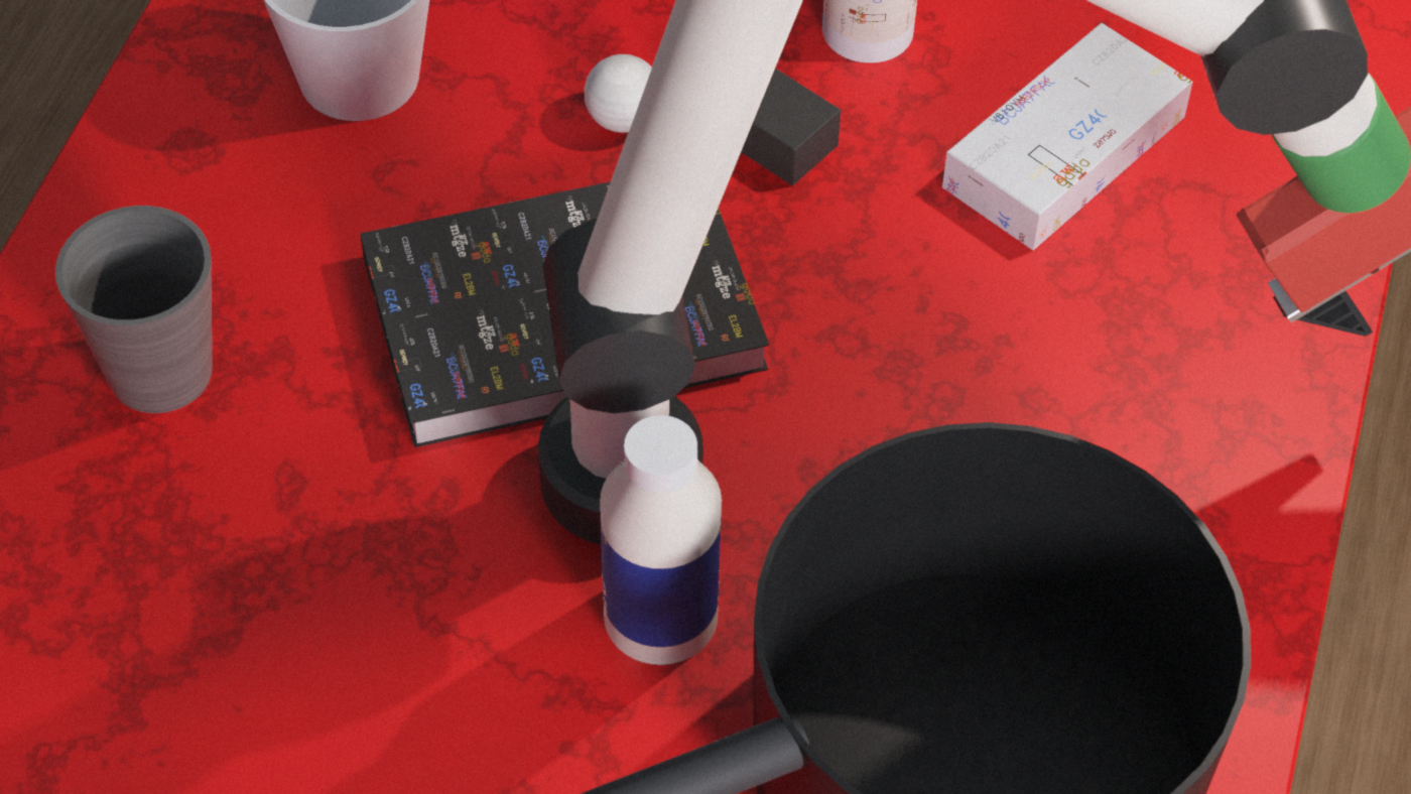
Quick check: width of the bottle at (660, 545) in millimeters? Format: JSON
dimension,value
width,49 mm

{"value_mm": 49}

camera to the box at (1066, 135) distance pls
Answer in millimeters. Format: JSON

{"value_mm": 1321}

